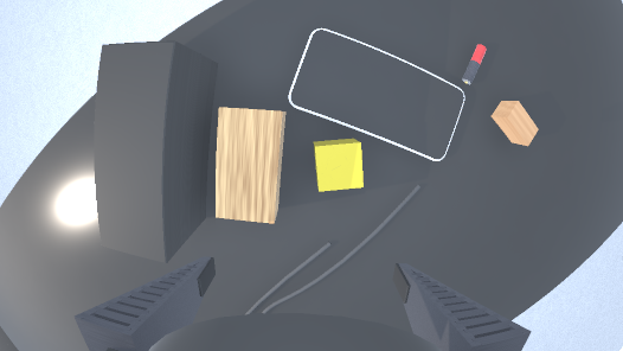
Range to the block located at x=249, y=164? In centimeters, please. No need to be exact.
22 cm.
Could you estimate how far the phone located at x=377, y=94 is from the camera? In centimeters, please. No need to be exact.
24 cm.
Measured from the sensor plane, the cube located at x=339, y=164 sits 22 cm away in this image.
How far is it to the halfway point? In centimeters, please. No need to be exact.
11 cm.
